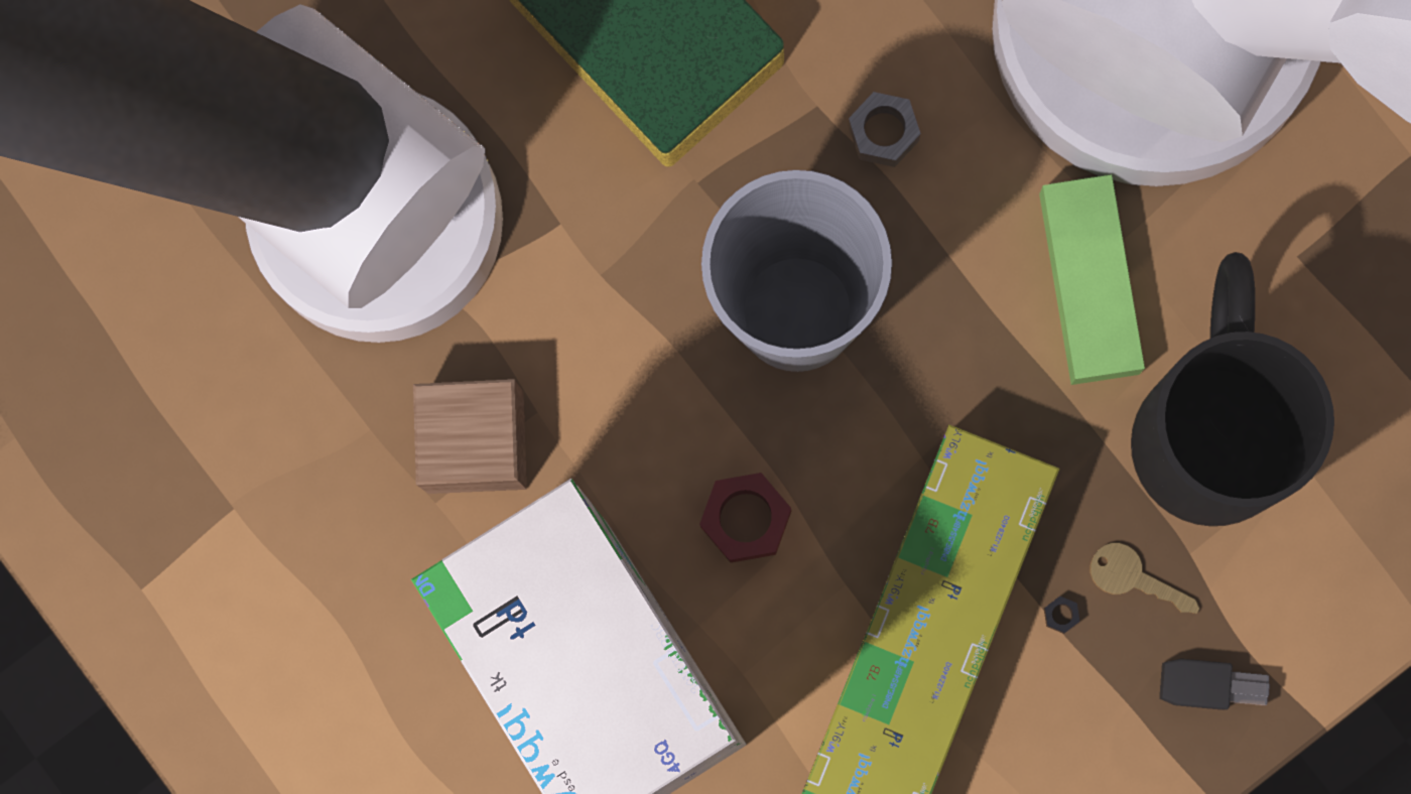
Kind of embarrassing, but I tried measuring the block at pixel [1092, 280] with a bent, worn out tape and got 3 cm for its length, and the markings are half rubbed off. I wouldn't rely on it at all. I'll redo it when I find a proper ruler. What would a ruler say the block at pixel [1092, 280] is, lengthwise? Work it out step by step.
Depth ≈ 113.9 cm
Edges: (1074, 181), (1108, 379)
Apparent span = √((1108 − 1074)² + (379 − 181)²) = 201 px
Focal length ≈ 2860 px
Physical span = depth × apparent span / focal length = 113.9 × 201 / 2860 = 8.0 cm
